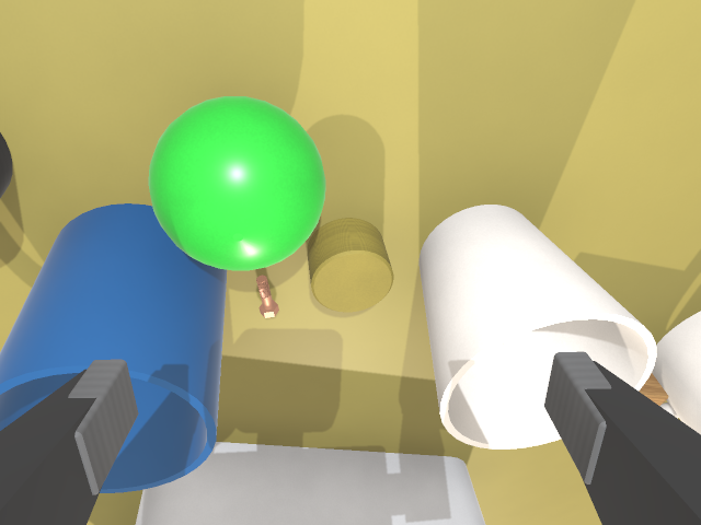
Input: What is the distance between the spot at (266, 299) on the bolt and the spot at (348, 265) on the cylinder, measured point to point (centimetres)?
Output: 5.1
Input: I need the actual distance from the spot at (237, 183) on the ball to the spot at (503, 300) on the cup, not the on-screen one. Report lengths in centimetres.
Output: 9.5
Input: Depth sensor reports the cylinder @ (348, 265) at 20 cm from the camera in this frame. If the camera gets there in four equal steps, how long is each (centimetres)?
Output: 5
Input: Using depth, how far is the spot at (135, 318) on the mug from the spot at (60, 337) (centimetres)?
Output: 2
